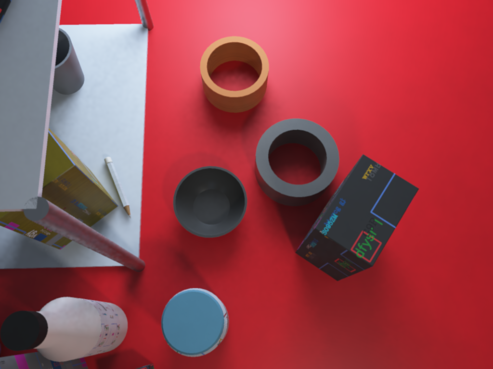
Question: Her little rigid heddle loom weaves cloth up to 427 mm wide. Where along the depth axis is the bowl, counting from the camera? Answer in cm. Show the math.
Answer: Real size: about 9.5 cm
Opposite edges: (173, 202), (246, 202)
Size in pixels = 246 - 173 = 73 px
Focal length: about 460 px
Distance = focal length * real size / size in pixels = 460 * 9.5 / 73 = 59.9 cm
